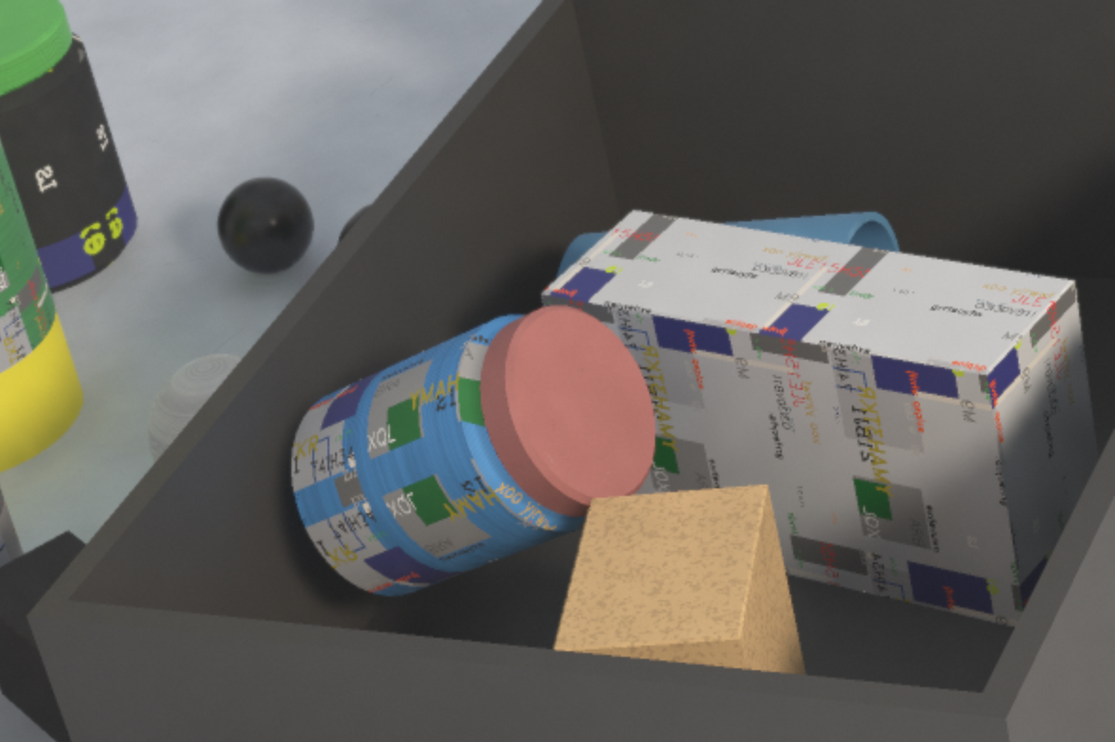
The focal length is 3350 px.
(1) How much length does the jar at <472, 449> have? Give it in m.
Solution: 0.118
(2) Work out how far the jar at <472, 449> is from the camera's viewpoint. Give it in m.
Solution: 1.025
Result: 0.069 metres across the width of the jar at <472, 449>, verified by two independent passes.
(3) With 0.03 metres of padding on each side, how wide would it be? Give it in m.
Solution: 0.129
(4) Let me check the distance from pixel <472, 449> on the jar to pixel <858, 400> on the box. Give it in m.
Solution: 0.125
